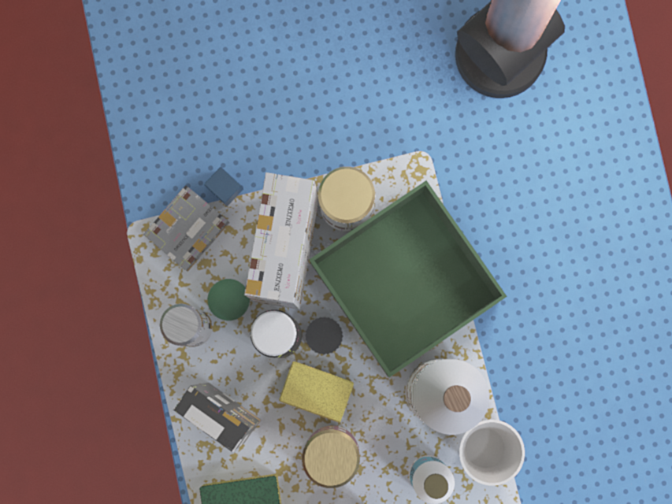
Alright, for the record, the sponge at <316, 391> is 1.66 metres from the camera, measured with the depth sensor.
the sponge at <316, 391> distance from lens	1.66 metres.
